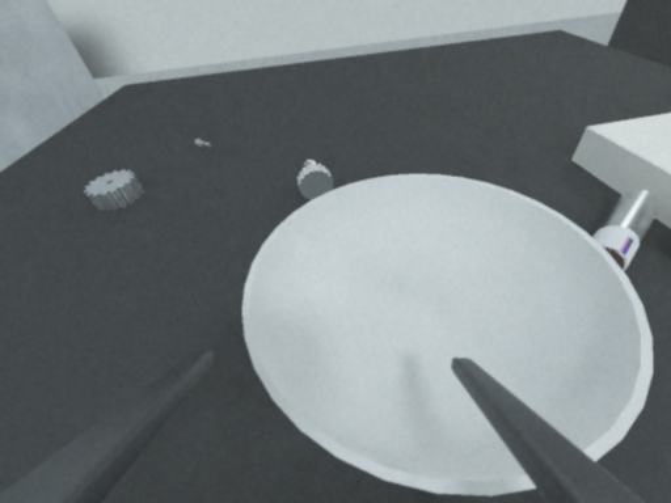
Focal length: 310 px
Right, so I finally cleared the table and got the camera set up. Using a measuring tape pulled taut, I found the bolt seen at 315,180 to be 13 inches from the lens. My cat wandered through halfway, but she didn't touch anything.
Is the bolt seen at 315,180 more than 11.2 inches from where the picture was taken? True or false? True
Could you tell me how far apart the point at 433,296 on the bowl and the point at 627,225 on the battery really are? 6.1 inches
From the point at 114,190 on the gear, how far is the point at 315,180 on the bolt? 9.4 inches
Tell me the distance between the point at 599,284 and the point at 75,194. 22 inches
